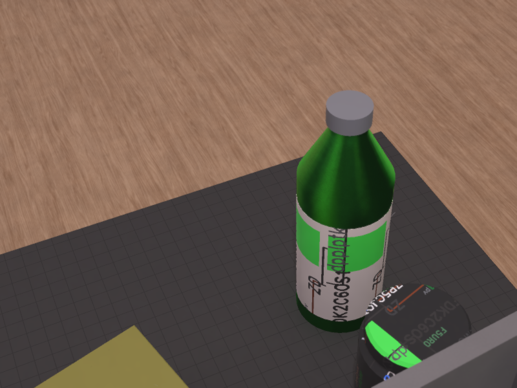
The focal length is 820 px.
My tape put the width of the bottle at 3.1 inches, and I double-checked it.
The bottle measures 3.1 inches across.
